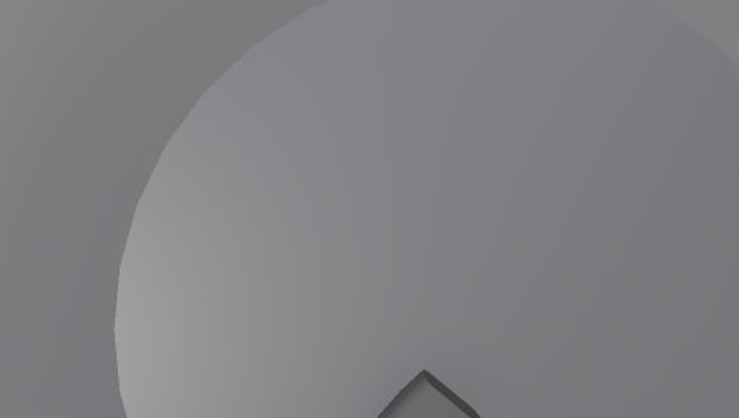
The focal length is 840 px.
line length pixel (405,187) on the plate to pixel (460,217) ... 12 millimeters
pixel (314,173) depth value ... 159 millimeters
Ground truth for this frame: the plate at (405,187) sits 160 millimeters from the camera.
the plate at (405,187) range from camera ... 160 millimeters
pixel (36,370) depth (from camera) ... 159 millimeters
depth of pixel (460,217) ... 161 millimeters
